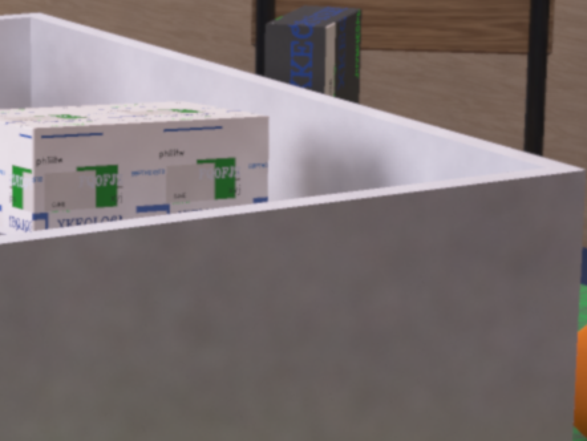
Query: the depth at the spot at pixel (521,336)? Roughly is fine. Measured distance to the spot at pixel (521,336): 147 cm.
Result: 147 cm
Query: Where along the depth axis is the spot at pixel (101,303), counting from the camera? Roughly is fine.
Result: approximately 131 cm
